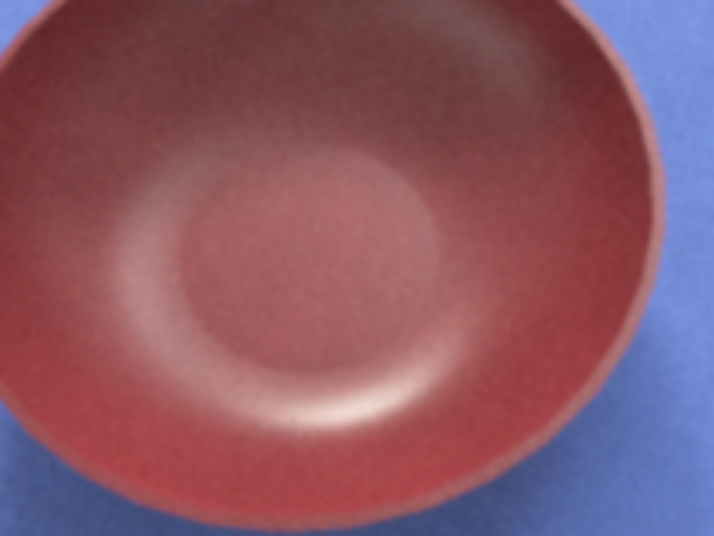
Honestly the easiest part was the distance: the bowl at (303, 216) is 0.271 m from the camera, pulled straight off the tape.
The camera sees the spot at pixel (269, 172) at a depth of 0.277 m.
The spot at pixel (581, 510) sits 0.241 m from the camera.
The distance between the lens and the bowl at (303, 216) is 0.271 m.
